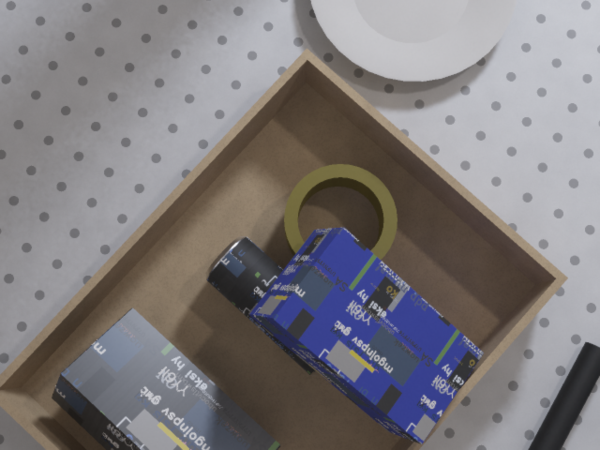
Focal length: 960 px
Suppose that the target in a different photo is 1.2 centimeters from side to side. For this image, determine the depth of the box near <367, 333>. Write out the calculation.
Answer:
Real span ≈ 10.4 cm
Edge pixels: (330, 382), (410, 287)
Apparent span = √((410 − 330)² + (382 − 287)²) = 124 px
Distance from the camera = focal length × real span ÷ apparent span = 960 × 10.4 ÷ 124 = 80.5 cm
